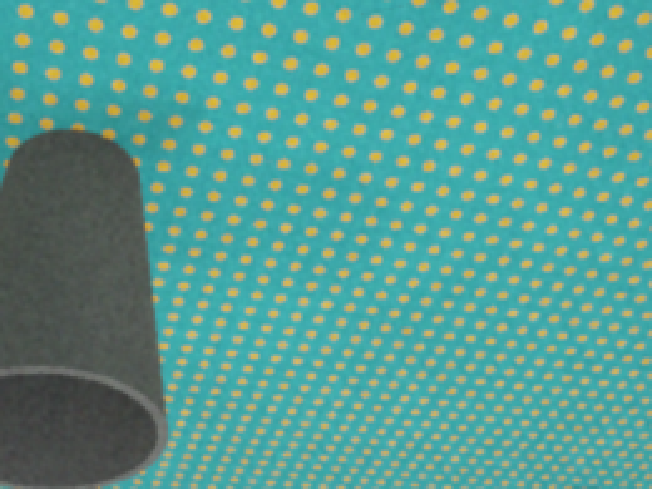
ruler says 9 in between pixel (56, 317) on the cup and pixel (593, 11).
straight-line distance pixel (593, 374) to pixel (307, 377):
7 in
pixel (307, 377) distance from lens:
20 in
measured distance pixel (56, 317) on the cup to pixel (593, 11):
9 in
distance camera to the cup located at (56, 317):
11 in
